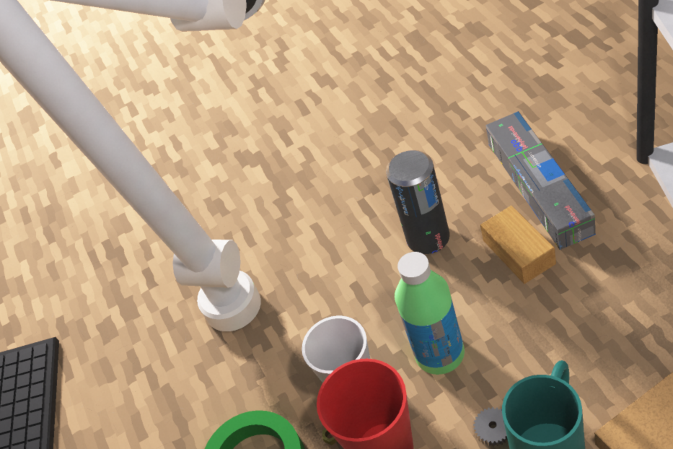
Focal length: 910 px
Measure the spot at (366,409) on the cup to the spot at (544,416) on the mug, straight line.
approximately 7.1 in
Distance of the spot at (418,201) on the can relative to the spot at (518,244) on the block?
approximately 4.9 in
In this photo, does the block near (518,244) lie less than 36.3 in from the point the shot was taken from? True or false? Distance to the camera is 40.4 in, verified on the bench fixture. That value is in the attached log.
false
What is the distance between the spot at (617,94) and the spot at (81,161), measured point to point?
approximately 30.1 in
